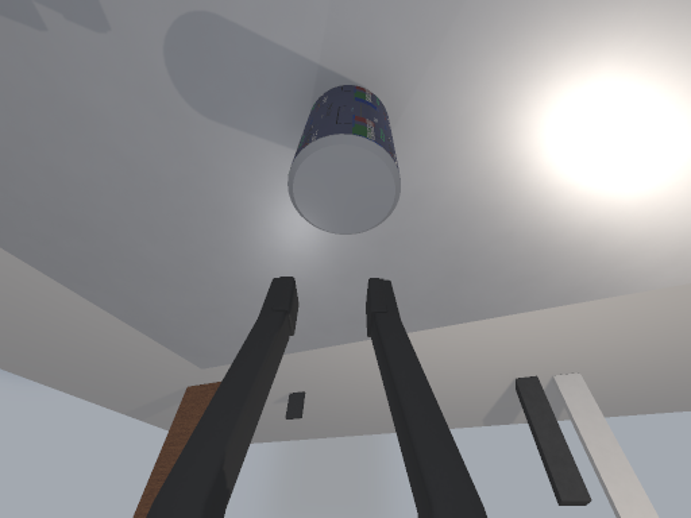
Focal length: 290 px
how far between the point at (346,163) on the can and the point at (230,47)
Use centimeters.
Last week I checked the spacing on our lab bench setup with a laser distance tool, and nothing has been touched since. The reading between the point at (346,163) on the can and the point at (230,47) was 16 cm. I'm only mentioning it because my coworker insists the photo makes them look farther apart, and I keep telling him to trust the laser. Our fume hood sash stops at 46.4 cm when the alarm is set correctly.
16 centimetres
